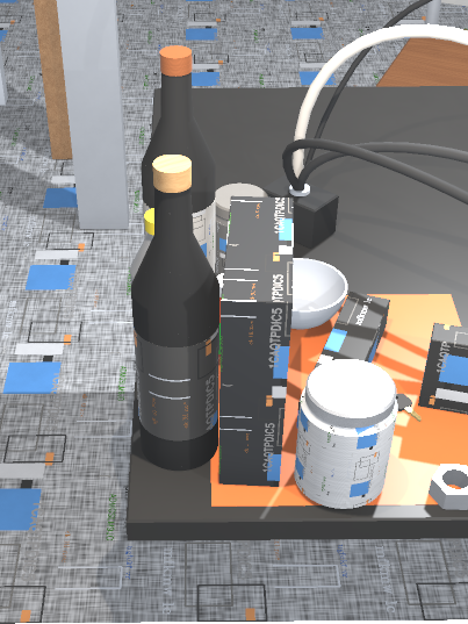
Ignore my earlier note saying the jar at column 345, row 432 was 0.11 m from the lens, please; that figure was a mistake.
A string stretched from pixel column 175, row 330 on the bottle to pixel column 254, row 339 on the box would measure 0.07 m.
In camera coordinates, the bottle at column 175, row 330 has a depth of 0.81 m.
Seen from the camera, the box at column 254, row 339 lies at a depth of 0.8 m.
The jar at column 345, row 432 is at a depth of 0.82 m.
